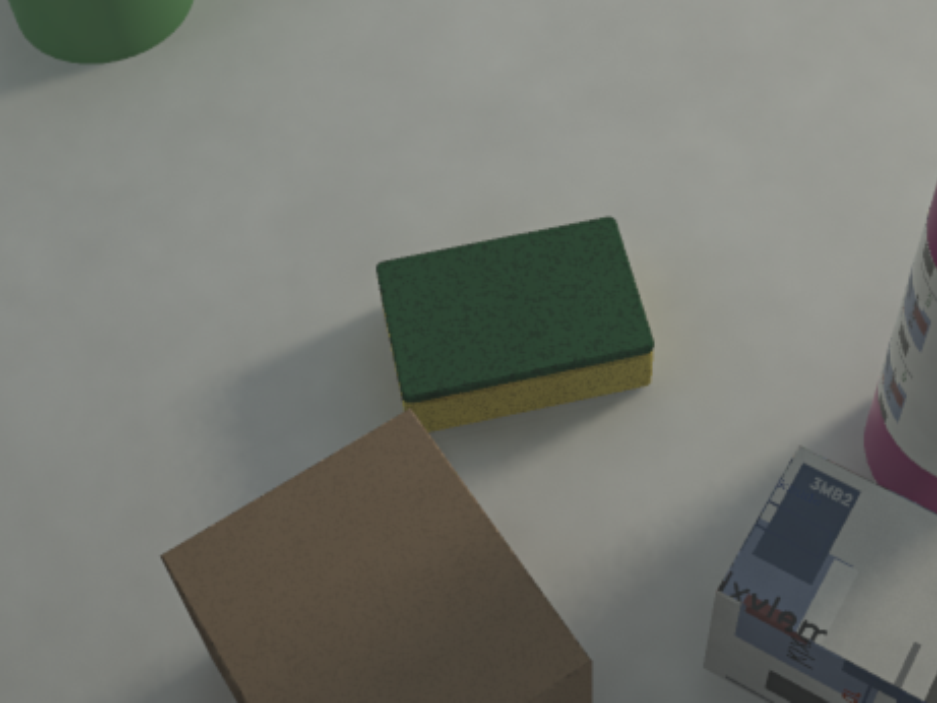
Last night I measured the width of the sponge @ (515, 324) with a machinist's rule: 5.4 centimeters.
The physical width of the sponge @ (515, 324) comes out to 5.4 centimeters.
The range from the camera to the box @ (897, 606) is 41.4 centimeters.
